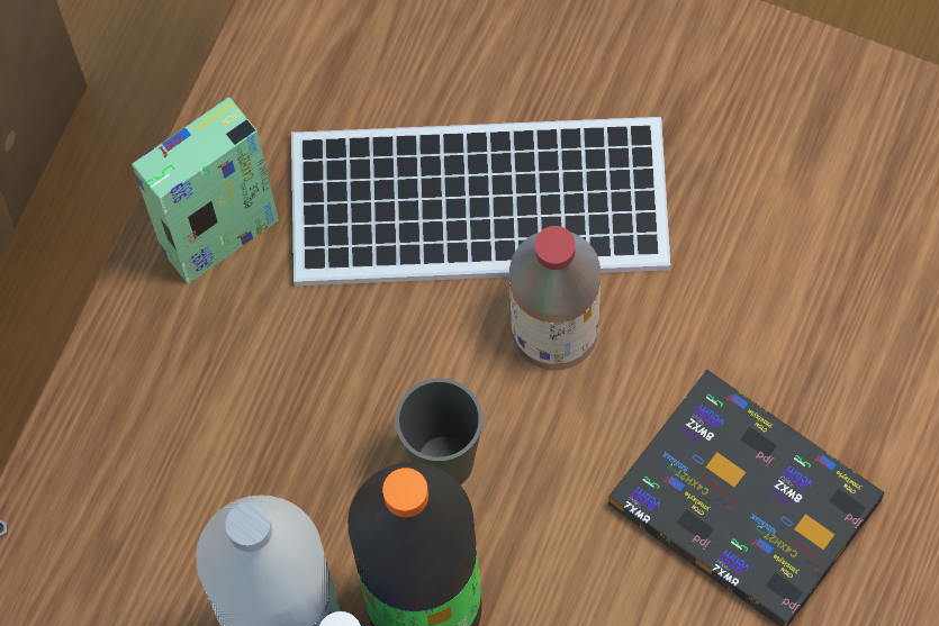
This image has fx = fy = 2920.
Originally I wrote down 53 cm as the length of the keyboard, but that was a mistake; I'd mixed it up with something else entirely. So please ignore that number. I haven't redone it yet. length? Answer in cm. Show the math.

Depth ≈ 234.8 cm
Endpoints: (293, 209), (665, 193)
Apparent size = sqrt((665 - 293)^2 + (209 - 193)^2) = 372 px
Real size = depth * apparent size / focal length = 234.8 * 372 / 2920 = 29.9 cm
